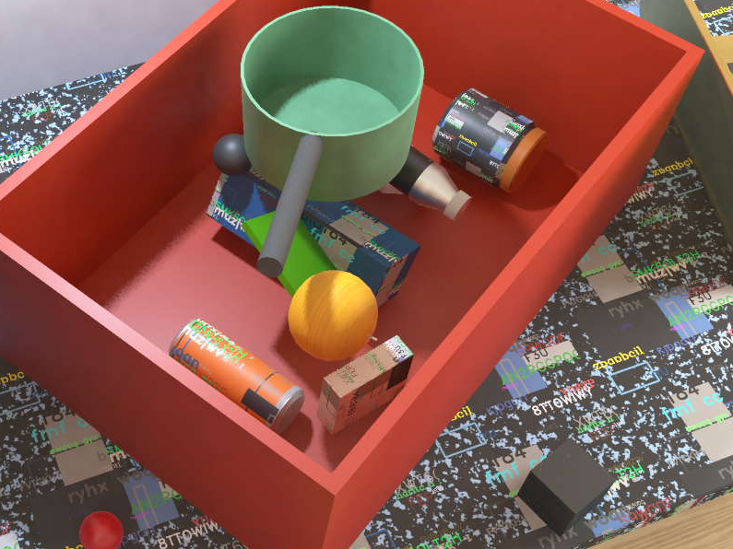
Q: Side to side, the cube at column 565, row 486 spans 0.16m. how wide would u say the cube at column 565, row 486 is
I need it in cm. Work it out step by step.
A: Physical size ≈ 16.0 cm (as stated)
There's nothing to calculate: the width is 16.0 cm.
